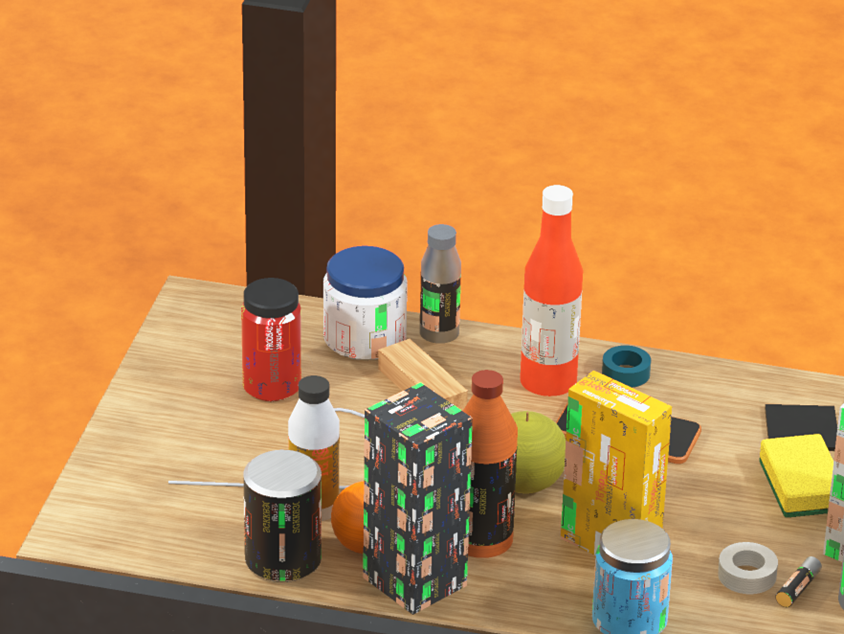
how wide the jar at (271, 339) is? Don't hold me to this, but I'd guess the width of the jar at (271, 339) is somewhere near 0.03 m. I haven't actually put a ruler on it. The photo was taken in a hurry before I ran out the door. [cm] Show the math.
Distance from the camera ~ 335.8 cm
Opposite edges: (242, 339), (300, 339)
Apparent size = 300 - 242 = 58 px
Focal length ~ 3280 px
Actual size = distance from the camera * apparent size / focal length = 335.8 * 58 / 3280 = 5.9 cm
